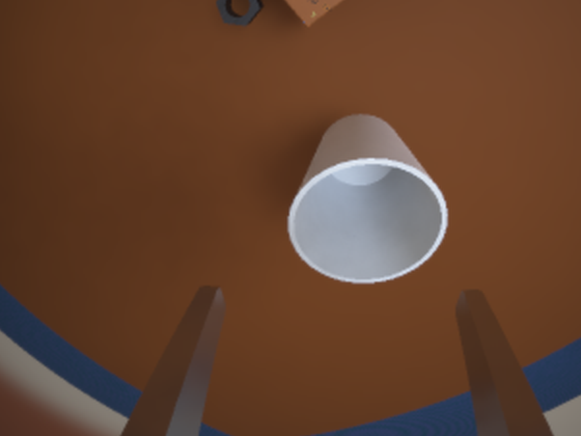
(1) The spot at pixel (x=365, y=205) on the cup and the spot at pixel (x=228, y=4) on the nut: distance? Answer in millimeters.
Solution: roughly 171 mm
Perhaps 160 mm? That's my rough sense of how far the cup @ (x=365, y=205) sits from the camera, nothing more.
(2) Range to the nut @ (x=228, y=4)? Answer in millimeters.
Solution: roughly 203 mm
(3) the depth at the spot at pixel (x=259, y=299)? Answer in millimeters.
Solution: roughly 385 mm
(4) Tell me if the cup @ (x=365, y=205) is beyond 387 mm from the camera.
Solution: nope
